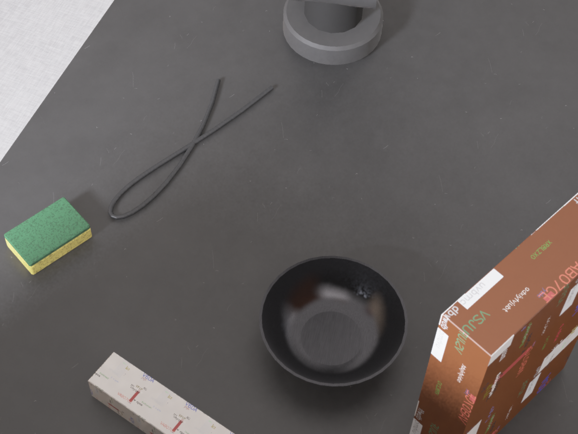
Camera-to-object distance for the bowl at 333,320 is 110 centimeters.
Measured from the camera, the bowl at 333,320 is 110 centimeters away.
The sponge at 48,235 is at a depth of 112.7 centimeters.
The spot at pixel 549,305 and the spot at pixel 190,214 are 44.6 centimeters apart.
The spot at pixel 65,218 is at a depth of 113.9 centimeters.
